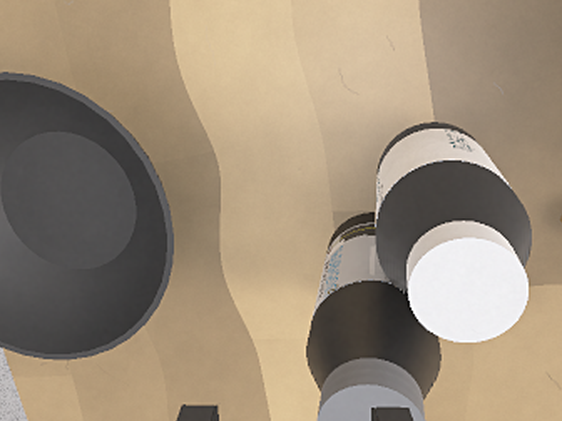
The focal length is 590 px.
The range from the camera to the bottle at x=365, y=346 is 178 millimeters.
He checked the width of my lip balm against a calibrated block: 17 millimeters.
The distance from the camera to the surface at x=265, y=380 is 311 millimeters.
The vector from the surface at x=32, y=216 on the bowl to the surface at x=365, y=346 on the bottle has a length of 196 millimeters.
